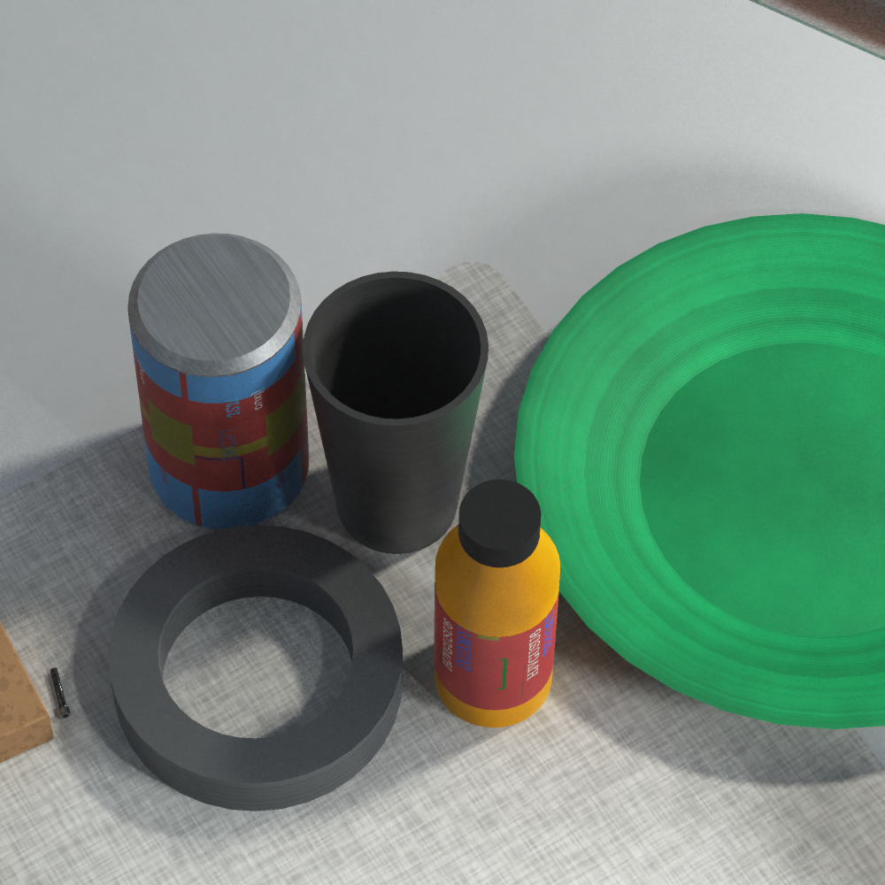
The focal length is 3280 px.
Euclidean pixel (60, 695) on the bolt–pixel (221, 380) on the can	0.15 metres
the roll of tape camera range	1.25 metres
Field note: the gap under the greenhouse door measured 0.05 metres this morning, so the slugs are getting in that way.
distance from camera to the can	1.24 metres
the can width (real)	0.06 metres
